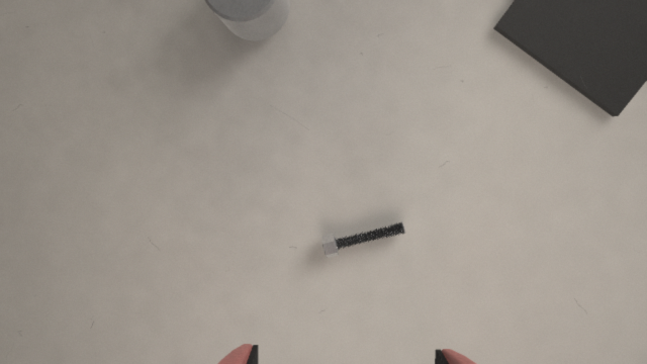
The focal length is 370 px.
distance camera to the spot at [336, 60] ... 172 millimetres
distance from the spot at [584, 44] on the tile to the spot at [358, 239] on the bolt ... 132 millimetres
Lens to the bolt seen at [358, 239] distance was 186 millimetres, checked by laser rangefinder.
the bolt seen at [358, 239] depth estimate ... 186 millimetres
